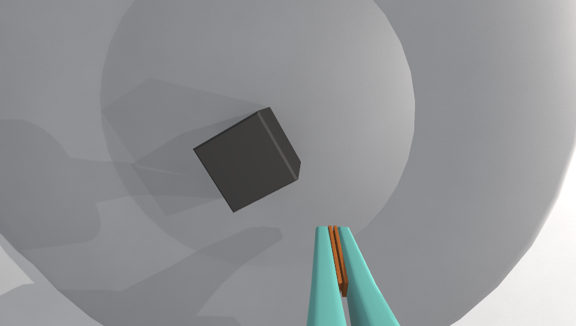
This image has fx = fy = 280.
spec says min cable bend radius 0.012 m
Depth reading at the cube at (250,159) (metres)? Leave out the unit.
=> 0.107
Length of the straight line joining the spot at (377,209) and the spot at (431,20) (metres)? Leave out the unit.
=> 0.086
